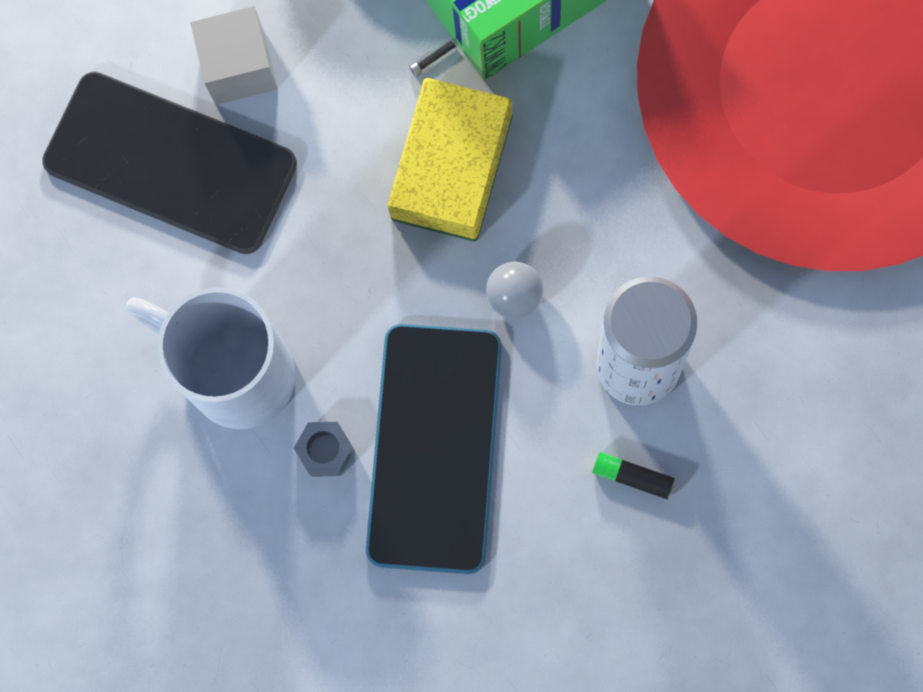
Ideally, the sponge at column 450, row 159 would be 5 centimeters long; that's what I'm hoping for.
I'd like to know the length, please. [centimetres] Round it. Approximately 9 centimeters
